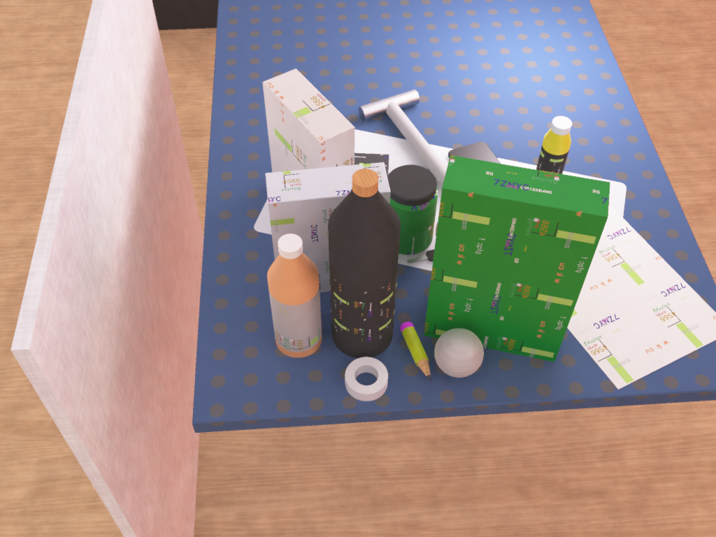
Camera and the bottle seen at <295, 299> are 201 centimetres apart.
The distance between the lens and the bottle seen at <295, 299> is 201 centimetres.
